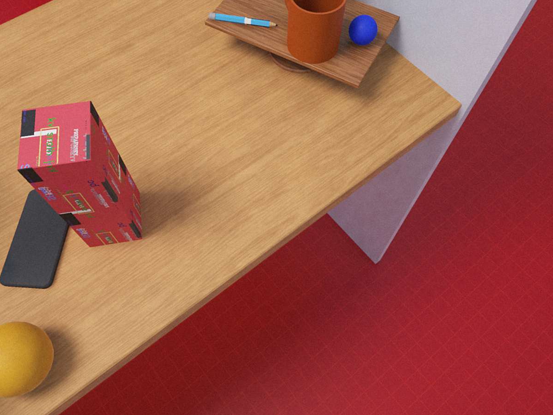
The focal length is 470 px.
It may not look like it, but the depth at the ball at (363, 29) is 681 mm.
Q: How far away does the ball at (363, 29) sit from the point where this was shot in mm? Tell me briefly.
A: 681 mm, as you mentioned.
